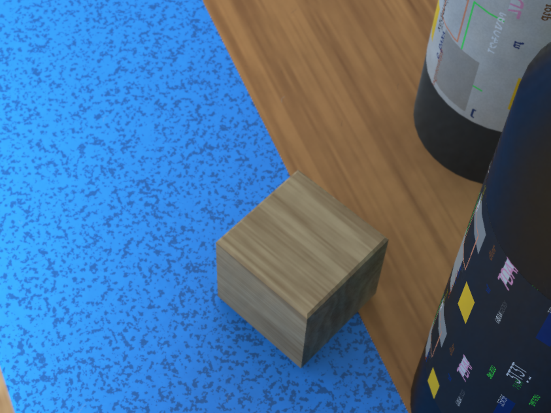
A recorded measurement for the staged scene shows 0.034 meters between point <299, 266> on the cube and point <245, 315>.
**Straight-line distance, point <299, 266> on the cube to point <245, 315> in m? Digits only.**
0.034

